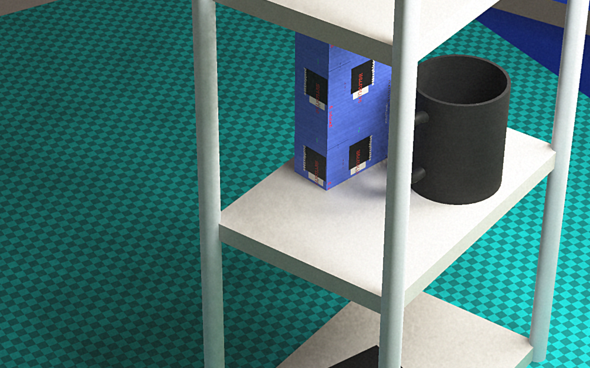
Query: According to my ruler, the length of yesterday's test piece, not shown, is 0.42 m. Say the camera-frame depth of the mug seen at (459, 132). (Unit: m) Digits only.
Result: 1.36
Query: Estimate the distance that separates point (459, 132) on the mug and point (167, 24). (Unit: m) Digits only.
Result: 0.86
